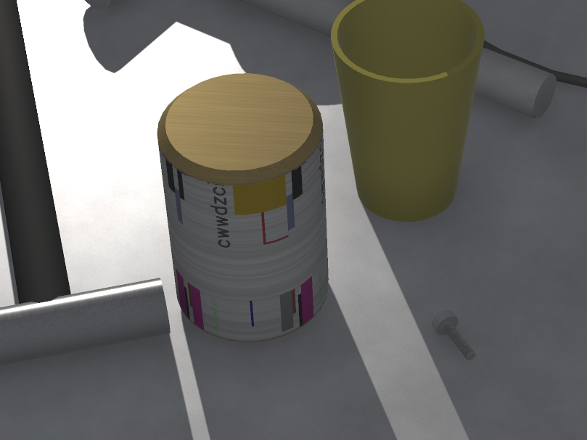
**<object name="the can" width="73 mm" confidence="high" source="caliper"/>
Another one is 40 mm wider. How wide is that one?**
113 mm

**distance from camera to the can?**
786 mm

